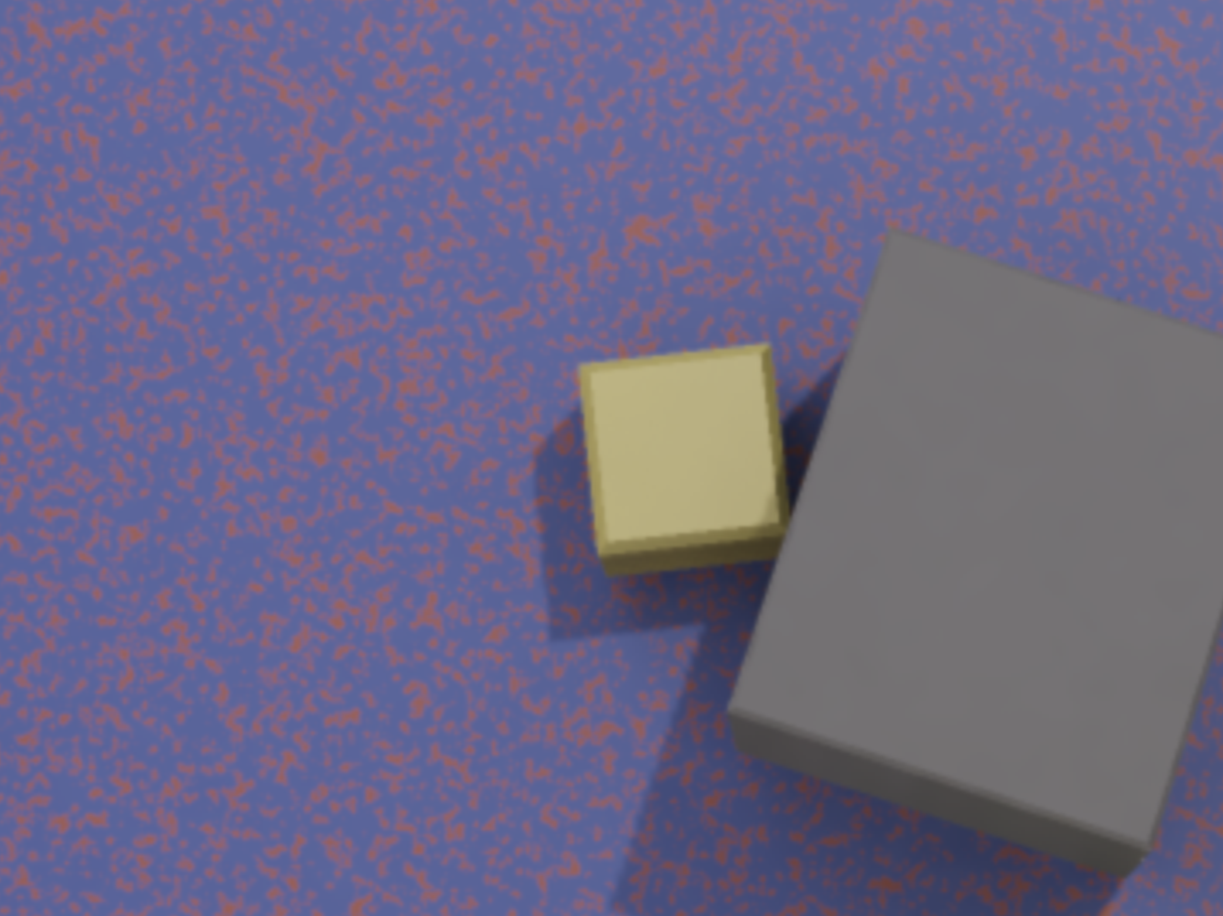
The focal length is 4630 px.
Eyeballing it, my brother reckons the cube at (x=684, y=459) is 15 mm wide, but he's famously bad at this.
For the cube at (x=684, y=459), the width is 23 mm.
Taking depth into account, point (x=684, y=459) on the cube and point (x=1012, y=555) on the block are 51 mm apart.
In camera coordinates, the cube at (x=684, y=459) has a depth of 566 mm.
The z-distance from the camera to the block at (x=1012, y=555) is 535 mm.
